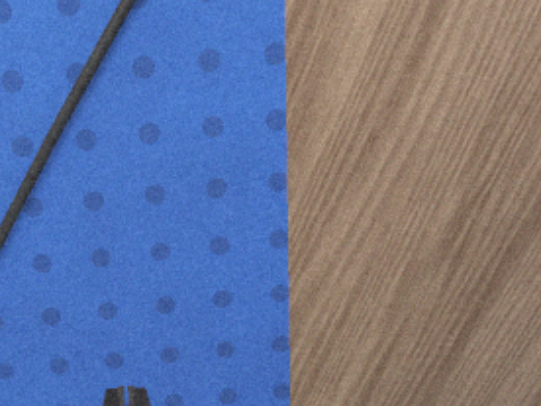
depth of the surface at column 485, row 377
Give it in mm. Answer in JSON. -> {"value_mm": 301}
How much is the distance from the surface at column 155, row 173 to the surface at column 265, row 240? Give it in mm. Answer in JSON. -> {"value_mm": 60}
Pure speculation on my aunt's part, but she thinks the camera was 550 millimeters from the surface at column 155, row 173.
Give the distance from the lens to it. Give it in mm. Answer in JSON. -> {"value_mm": 222}
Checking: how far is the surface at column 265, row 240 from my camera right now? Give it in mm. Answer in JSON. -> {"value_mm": 246}
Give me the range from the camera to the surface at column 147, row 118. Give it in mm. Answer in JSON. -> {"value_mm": 214}
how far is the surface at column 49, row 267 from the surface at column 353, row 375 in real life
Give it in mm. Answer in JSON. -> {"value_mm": 163}
